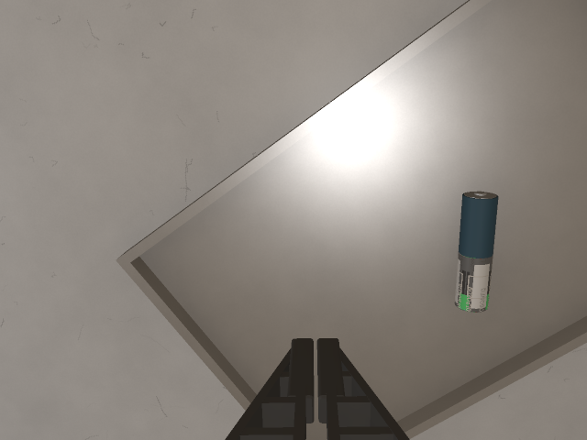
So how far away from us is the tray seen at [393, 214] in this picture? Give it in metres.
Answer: 0.276
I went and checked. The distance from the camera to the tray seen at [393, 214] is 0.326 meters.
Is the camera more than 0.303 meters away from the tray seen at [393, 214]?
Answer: Yes
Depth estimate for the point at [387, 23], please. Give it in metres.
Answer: 0.297
